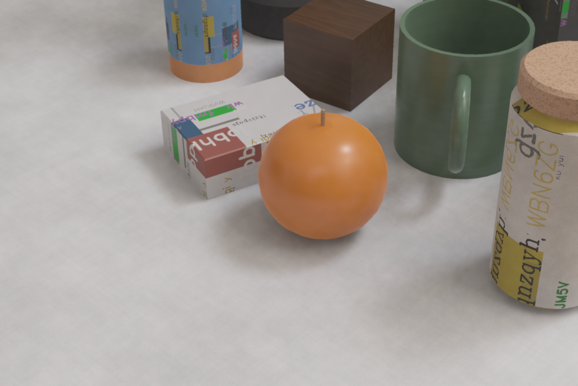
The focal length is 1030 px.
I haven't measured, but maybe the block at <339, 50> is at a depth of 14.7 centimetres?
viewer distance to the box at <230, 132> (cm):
64.7
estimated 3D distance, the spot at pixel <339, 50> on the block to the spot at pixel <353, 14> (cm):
3.6
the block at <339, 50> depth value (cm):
70
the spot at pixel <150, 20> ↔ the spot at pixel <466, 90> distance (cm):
33.8
